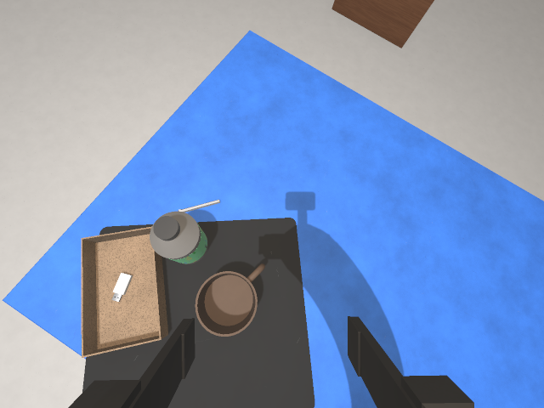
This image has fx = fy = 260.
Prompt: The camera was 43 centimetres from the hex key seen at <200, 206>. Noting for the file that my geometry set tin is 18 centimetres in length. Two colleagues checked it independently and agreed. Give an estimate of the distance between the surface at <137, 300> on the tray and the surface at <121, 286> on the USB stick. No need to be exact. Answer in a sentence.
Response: Going straight from the surface at <137, 300> on the tray to the surface at <121, 286> on the USB stick covers 3 centimetres.

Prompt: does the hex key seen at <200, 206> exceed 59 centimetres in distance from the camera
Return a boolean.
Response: False

